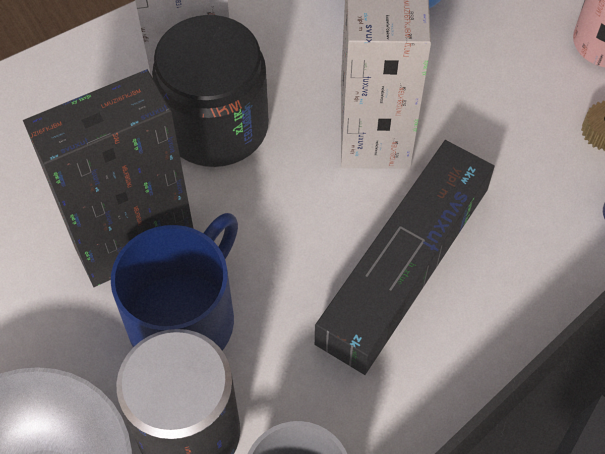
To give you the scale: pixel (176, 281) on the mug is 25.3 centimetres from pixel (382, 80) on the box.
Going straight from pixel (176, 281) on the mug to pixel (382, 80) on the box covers 25.3 centimetres.
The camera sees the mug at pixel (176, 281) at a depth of 94.1 centimetres.
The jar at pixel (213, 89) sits 91.2 centimetres from the camera.
